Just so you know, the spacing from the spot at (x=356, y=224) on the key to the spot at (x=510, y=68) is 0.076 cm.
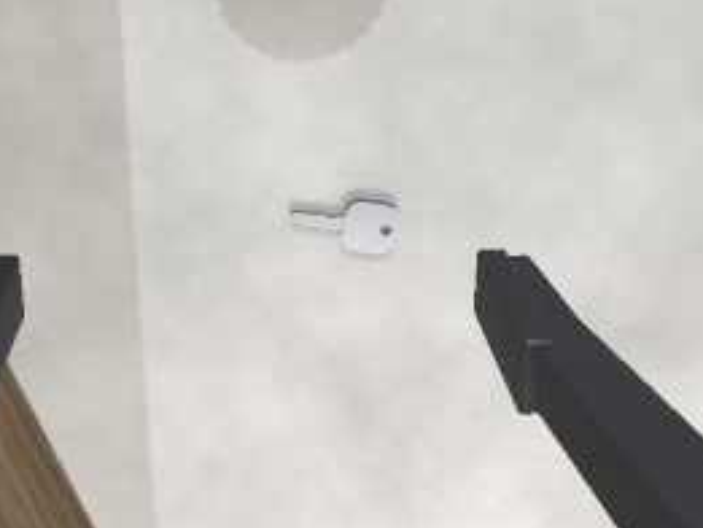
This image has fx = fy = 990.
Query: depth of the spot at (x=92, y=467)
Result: 0.401 m.
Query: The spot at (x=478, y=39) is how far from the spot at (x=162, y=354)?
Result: About 0.165 m, straight-line.
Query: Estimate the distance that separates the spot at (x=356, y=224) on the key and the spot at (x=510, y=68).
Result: It looks closer to 0.076 m, so I'd double-check that 0.076 cm.
